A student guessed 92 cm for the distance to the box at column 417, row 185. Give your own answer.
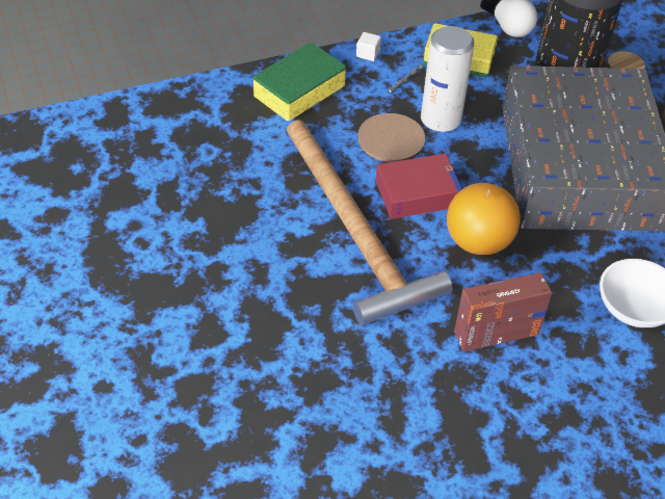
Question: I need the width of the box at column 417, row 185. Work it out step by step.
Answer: Depth ≈ 127.0 cm
Endpoints: (380, 192), (457, 179)
Size in pixels = √((457 - 380)² + (192 - 179)²) = 78 px
Focal length ≈ 1060 px
Real size = depth × size in pixels / focal length = 127.0 × 78 / 1060 = 9.3 cm
